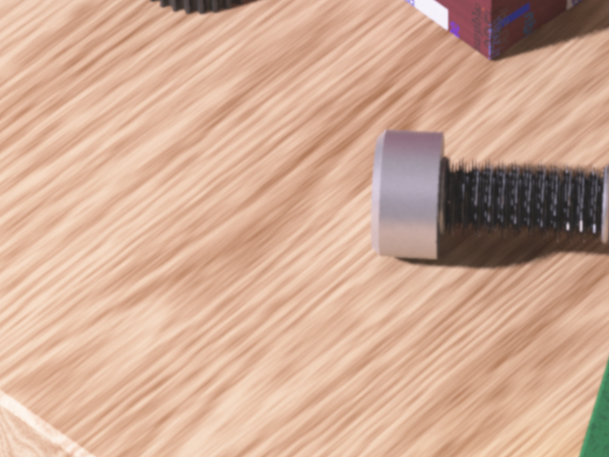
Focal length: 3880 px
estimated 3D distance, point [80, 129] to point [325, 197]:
67 millimeters
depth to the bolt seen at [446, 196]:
937 millimeters
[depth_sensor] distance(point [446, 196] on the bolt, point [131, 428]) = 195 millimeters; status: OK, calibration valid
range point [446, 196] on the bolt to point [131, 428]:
195 millimeters
